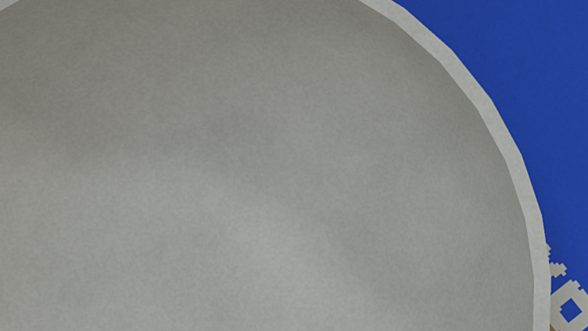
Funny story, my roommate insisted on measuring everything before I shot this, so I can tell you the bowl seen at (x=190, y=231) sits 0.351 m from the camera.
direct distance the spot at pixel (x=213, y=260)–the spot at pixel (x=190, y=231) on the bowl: 0.007 m
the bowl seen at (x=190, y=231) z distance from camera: 0.351 m
